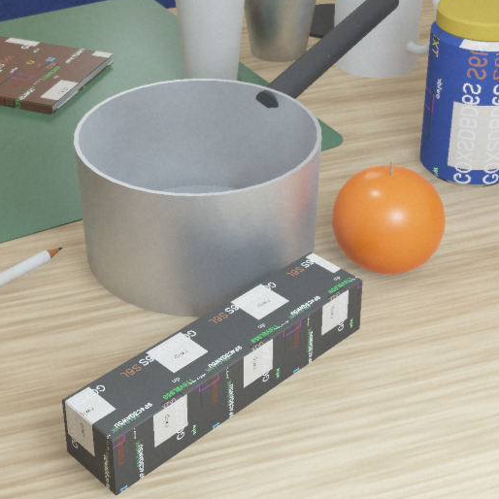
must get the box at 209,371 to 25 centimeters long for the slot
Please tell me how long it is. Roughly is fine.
Roughly 21 centimeters
